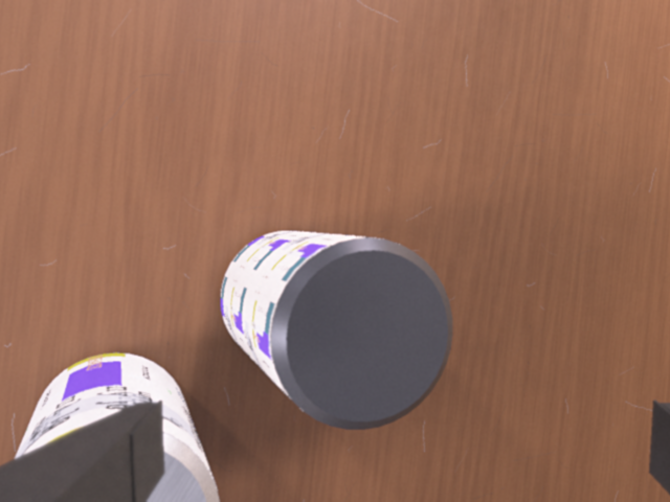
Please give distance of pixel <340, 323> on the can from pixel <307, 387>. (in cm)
2.3 cm or so.
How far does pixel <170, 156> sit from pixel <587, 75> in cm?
Approximately 24.3 cm.
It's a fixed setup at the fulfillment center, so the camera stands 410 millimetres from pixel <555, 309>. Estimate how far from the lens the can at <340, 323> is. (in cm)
That's 23.4 cm.
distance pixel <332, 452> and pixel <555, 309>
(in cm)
I get 16 cm.
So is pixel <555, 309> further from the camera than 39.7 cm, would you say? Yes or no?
Yes
